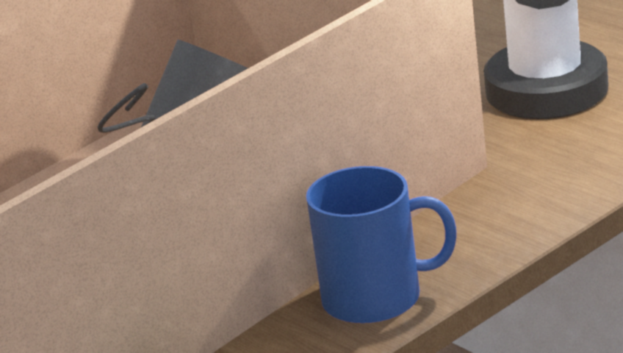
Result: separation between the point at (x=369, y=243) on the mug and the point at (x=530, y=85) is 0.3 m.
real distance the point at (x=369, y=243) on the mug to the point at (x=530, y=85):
0.3 m
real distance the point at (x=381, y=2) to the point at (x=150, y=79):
0.3 m
